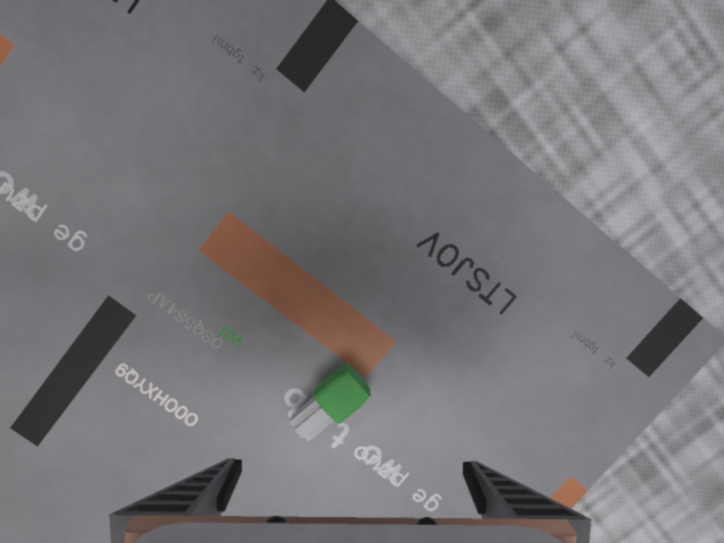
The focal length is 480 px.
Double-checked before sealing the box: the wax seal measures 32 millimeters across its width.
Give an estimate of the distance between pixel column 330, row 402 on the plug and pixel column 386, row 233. 72 millimeters
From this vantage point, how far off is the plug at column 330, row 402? 195 millimeters
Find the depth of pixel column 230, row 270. 198 millimeters
